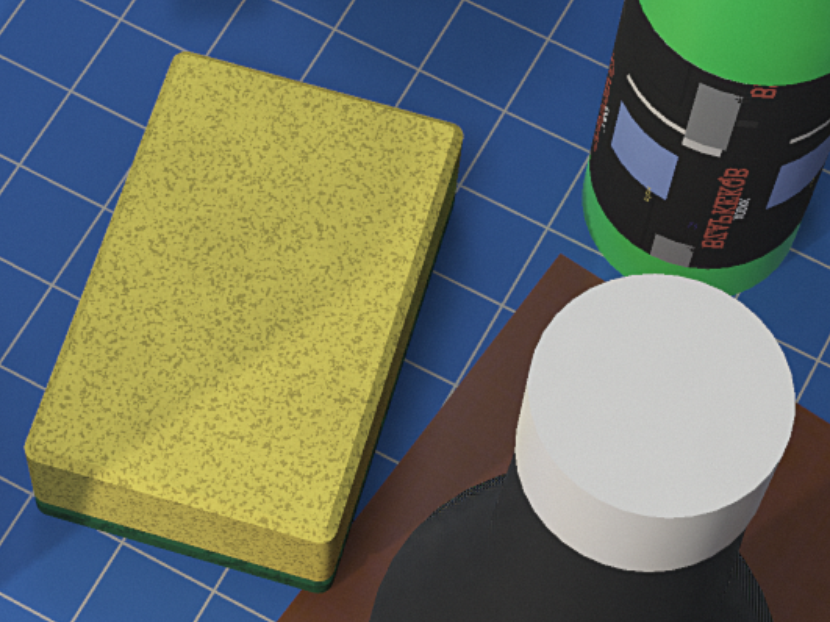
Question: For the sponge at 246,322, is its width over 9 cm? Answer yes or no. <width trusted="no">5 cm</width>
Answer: No.

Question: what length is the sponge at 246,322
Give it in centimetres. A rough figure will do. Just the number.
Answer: 10

